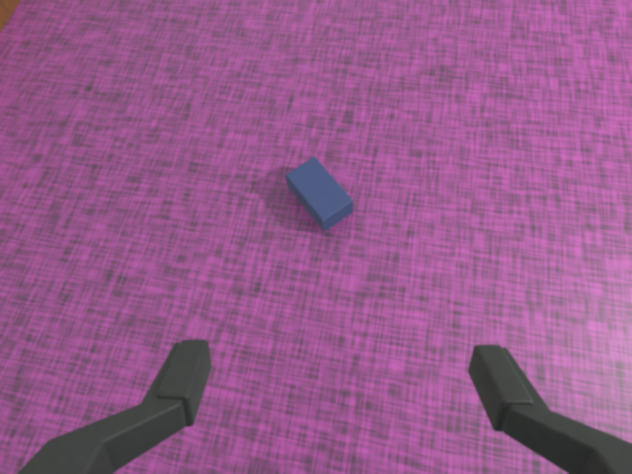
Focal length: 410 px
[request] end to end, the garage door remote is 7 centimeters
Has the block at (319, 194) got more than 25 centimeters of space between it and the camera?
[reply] yes
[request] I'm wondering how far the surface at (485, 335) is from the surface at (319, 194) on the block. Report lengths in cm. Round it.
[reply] 17
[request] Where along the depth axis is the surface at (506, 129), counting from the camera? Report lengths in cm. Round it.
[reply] 39
